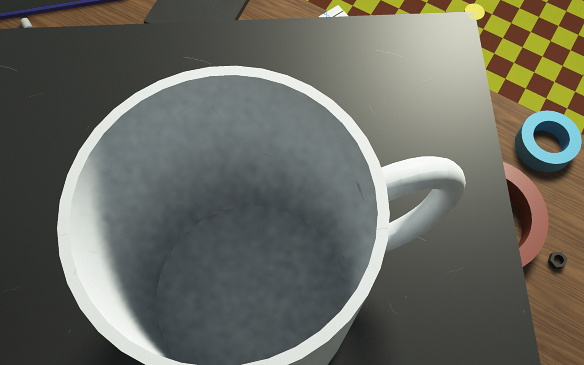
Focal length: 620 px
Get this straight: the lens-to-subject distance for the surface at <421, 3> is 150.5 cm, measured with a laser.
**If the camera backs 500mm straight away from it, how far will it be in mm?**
2005mm

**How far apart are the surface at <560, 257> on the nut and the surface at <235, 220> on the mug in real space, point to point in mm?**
About 358mm

